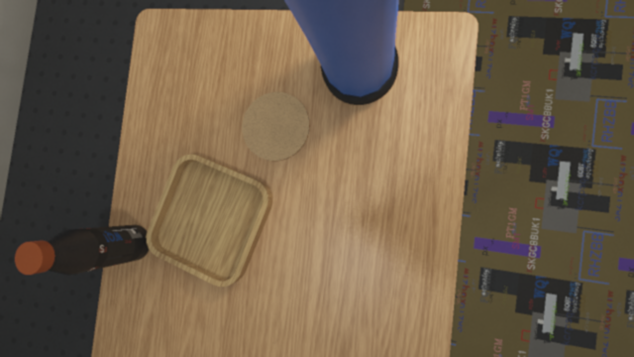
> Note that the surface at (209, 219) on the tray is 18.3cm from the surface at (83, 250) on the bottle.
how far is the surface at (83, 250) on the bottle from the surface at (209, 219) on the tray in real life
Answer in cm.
18.3cm.
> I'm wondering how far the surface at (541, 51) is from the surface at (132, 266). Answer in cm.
147.3cm.
